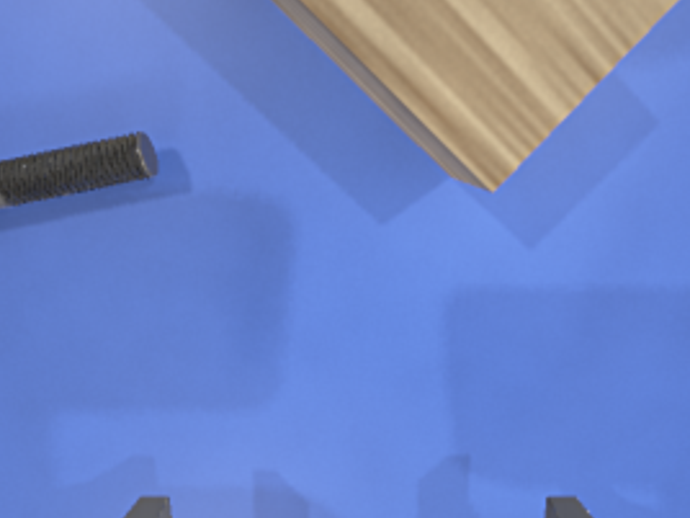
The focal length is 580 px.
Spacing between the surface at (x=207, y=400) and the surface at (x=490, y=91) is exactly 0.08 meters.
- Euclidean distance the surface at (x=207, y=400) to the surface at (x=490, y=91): 0.08 meters.
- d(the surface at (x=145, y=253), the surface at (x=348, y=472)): 0.06 meters.
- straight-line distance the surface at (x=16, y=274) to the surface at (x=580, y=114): 0.11 meters.
